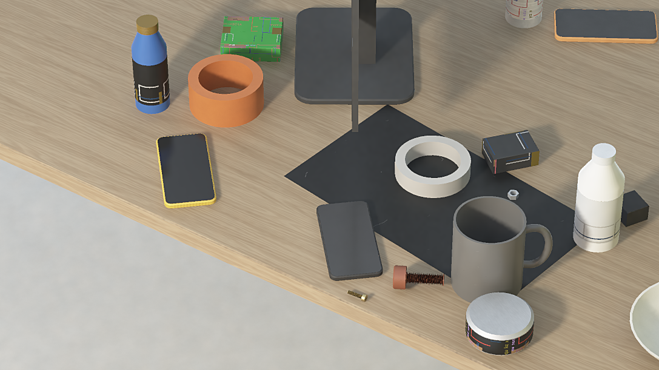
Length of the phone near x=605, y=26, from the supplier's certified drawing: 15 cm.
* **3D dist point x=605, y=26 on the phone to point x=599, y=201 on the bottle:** 49 cm
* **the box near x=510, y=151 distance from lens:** 308 cm
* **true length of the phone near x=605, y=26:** 15 cm
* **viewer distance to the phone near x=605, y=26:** 333 cm
